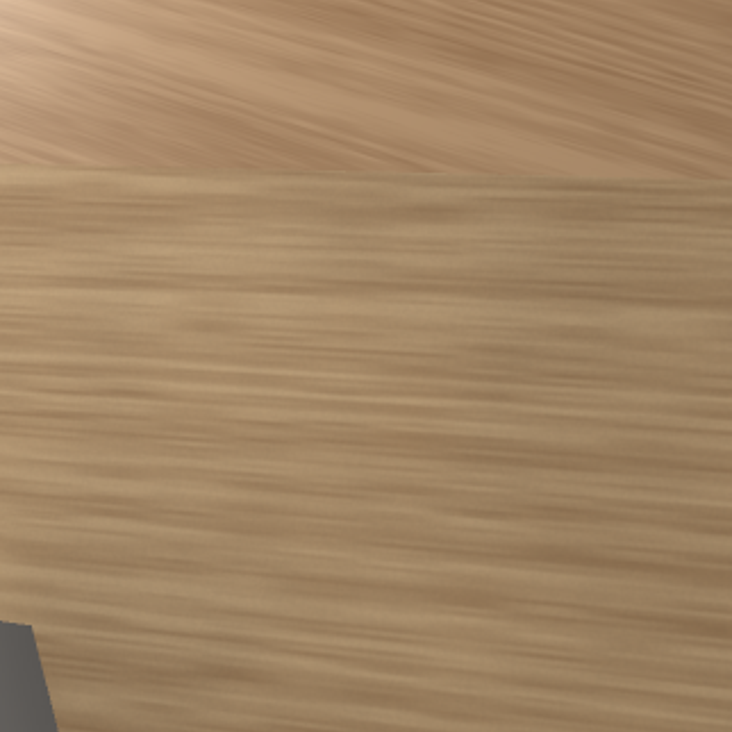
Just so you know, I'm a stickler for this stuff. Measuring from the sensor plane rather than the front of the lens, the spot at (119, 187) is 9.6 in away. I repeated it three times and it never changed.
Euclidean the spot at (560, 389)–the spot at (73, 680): 3.9 in.
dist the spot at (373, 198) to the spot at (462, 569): 2.7 in.
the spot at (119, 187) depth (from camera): 9.6 in.
